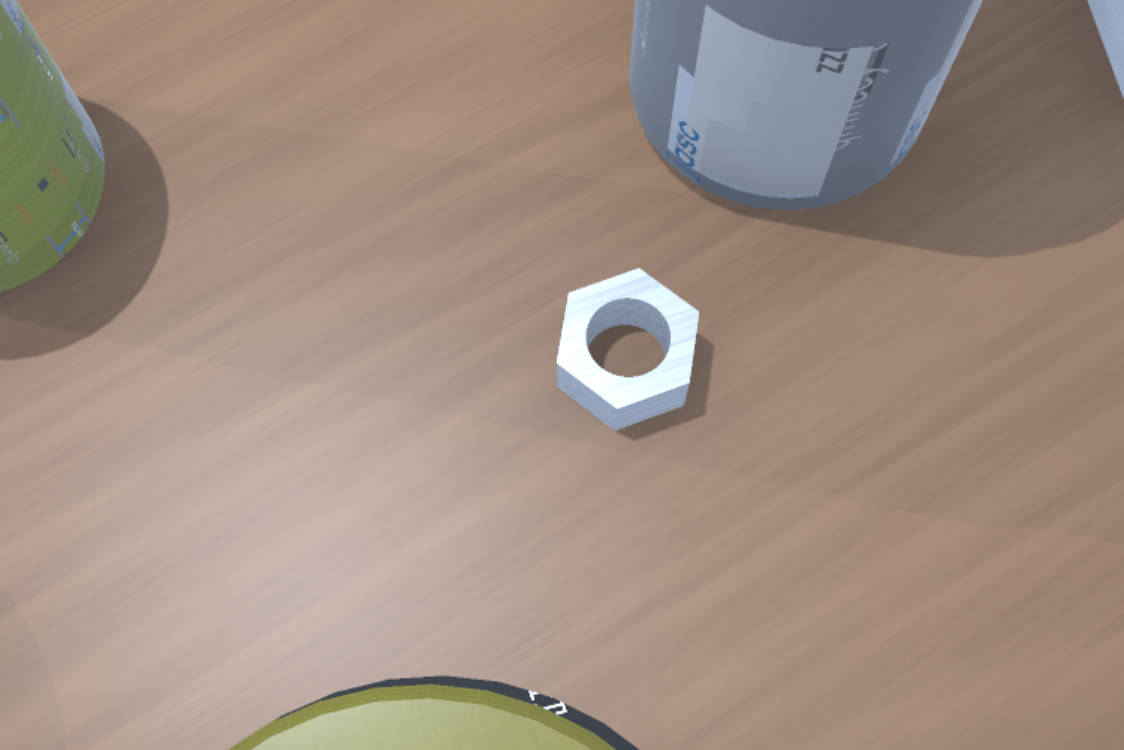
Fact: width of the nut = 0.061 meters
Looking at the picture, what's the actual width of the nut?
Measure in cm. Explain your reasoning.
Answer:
True size = 6.1 cm (your figure)
Answer: 6.1 cm
